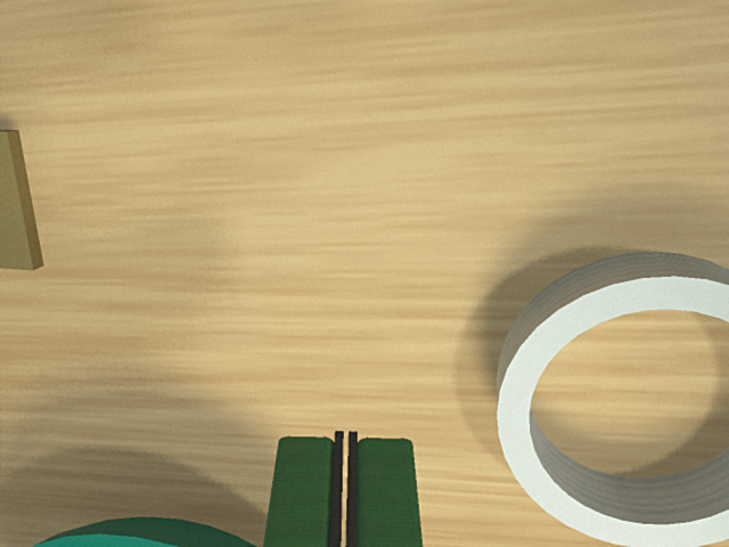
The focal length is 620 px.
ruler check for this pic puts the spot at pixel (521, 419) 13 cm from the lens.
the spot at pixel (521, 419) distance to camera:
13 cm
